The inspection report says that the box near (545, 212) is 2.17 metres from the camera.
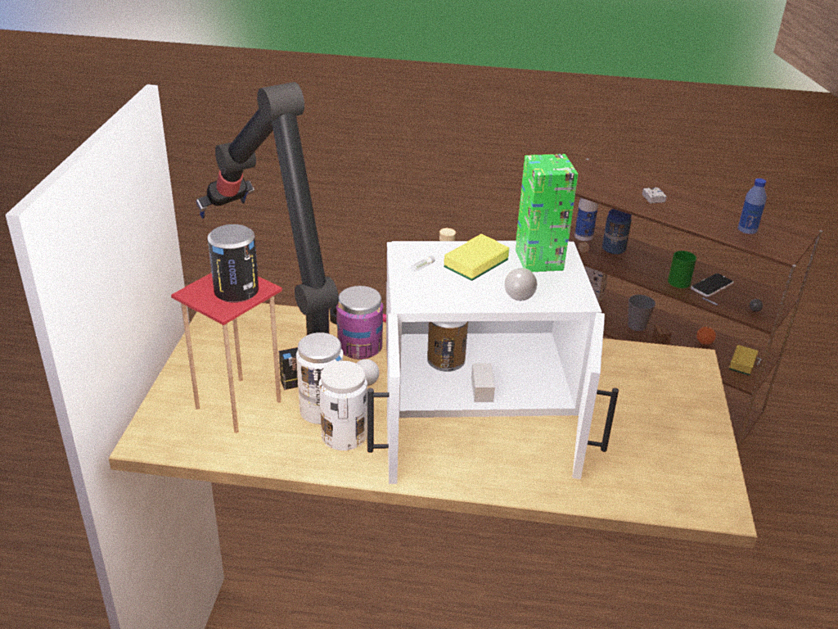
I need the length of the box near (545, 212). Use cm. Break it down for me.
Depth = 217.0 cm (given)
Opposite edges: (540, 271), (552, 154)
Apparent span = sqrt((552 - 540)**2 + (271 - 154)**2) = 118 px
Focal length ~ 910 px
True span = depth * apparent span / focal length = 217.0 * 118 / 910 = 28.1 cm
